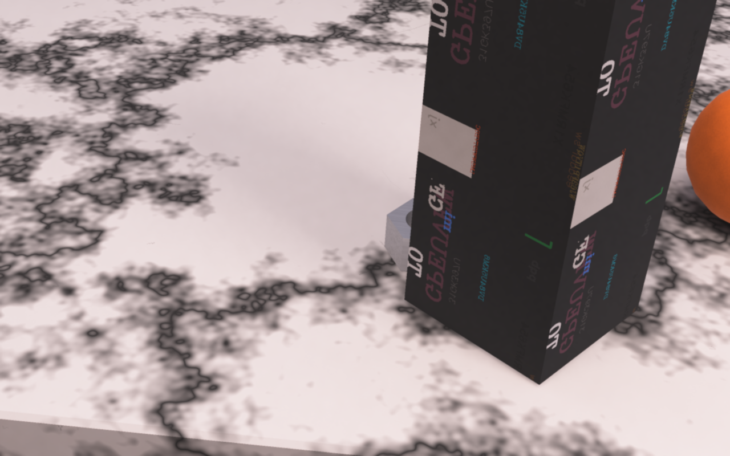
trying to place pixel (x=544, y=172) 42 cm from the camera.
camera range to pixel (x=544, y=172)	33 cm
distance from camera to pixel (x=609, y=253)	36 cm
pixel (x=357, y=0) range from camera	68 cm
